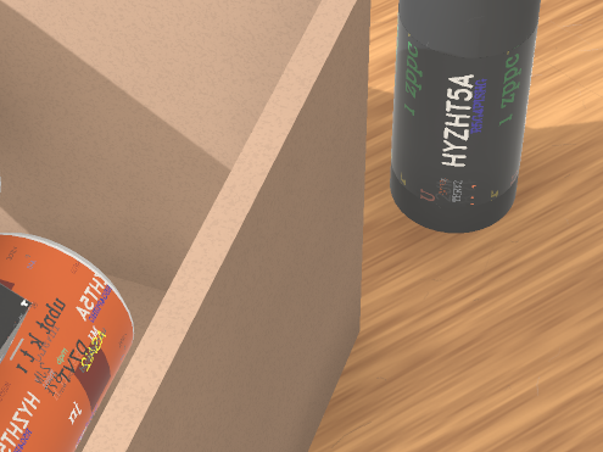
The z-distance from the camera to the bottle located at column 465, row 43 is 0.59 m.
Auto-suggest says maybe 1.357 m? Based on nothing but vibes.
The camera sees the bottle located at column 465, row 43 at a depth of 0.59 m.
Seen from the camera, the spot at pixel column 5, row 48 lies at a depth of 0.574 m.
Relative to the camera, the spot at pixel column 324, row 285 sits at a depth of 0.557 m.
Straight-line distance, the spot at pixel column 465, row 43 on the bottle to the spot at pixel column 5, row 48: 0.153 m.
